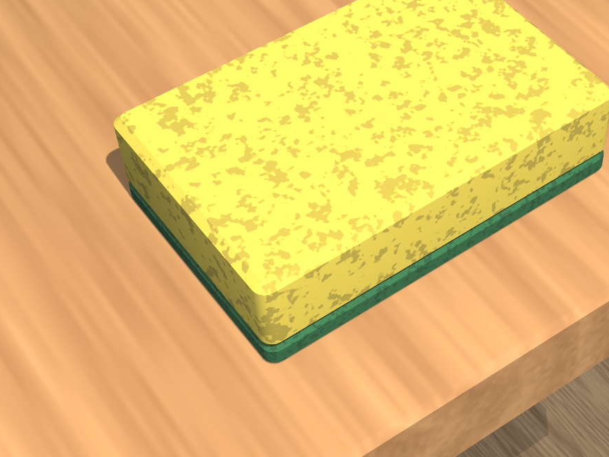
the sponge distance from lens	295 millimetres
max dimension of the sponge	103 millimetres
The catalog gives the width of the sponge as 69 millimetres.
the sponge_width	69 millimetres
